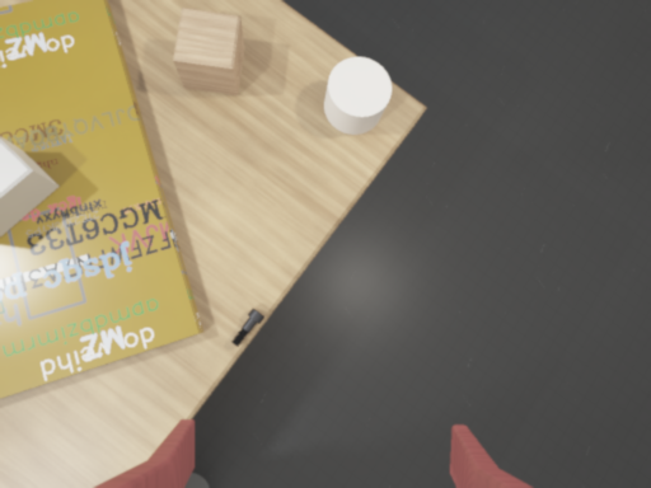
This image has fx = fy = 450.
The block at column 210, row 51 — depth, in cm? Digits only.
26.1
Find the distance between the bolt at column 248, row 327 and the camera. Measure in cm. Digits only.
26.3
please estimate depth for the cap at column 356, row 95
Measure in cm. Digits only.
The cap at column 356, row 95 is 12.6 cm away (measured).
12.6
